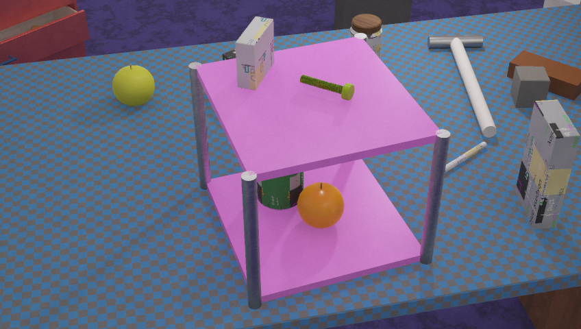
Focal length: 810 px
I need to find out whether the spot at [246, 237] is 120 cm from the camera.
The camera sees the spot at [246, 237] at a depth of 103.9 cm.
